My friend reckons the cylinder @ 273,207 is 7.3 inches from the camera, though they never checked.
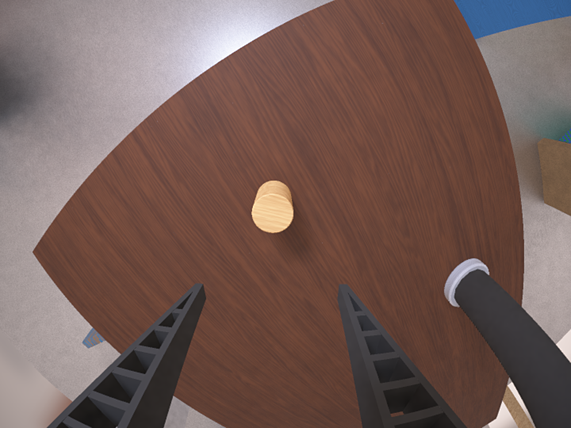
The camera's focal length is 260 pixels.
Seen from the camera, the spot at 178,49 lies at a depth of 37.7 inches.
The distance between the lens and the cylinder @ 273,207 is 10 inches.
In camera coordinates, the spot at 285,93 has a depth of 10.6 inches.
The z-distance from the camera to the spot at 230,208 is 12.4 inches.
